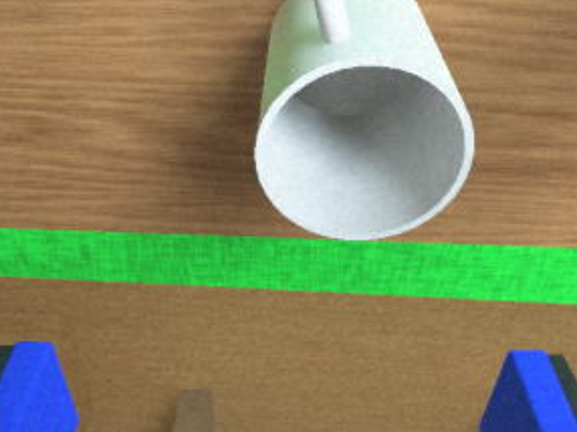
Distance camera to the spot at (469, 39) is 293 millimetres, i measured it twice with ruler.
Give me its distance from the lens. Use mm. 293
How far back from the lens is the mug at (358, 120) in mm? 310
